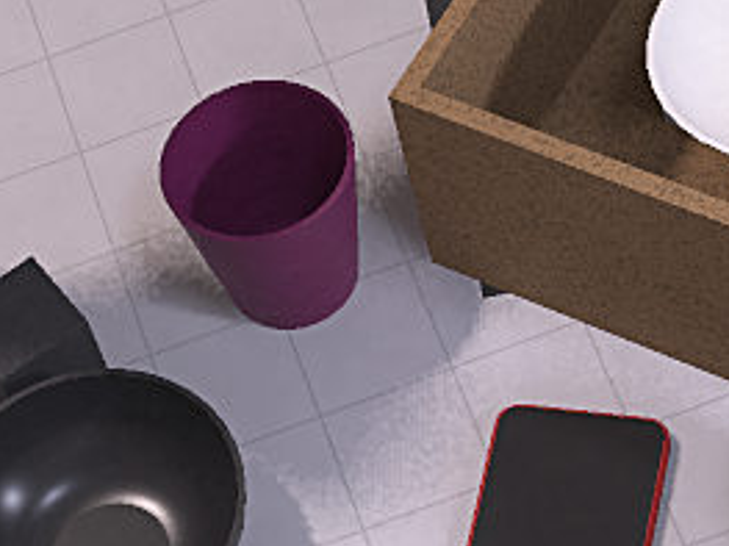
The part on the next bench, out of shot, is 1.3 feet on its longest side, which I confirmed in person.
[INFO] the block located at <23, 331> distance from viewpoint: 4.4 feet
